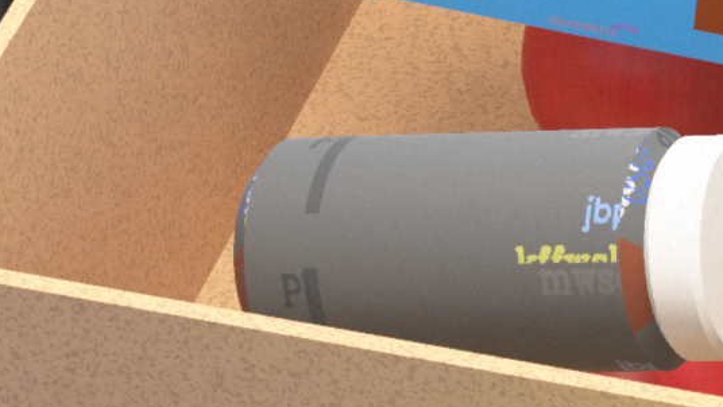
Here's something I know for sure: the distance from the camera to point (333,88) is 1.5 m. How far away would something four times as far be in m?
6

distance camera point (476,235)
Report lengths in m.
1.28

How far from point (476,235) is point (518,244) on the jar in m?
0.01

